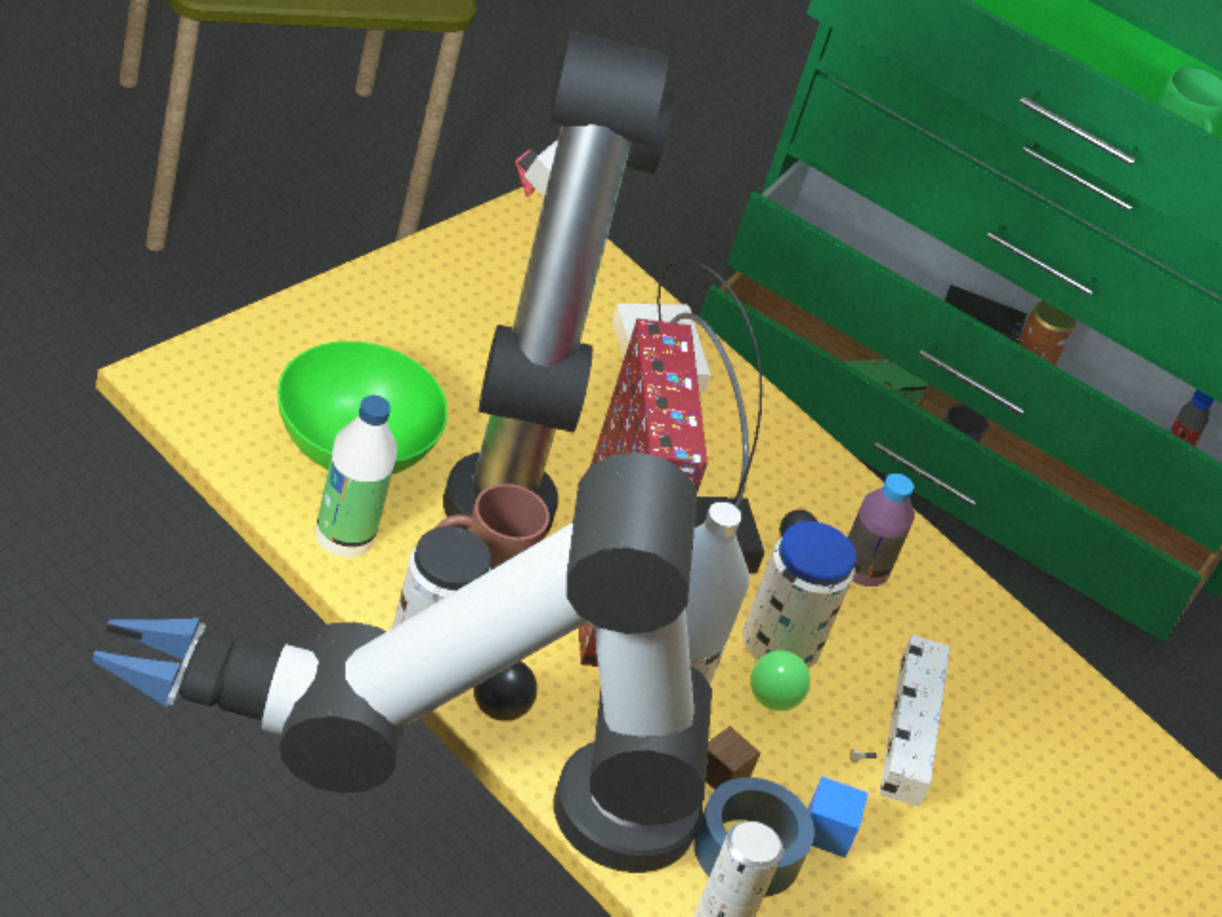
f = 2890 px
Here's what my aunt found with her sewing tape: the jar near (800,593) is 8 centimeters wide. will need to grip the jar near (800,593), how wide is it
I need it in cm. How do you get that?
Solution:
Actual size ≈ 8.0 cm (from the question)
No estimate is needed, so the answer is 8.0 cm.
